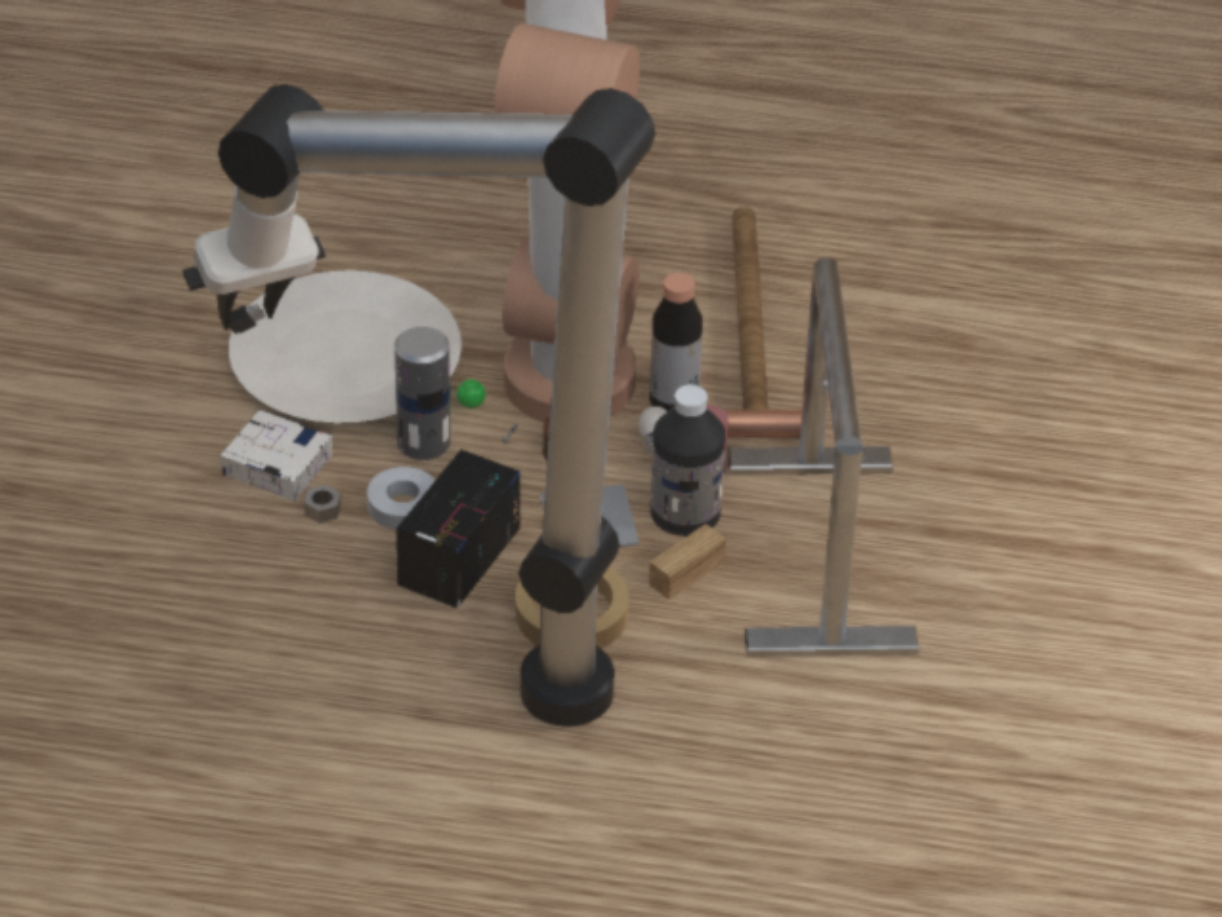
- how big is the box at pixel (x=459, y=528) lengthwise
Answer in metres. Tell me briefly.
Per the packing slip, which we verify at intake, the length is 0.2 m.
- It's 0.2 m long.
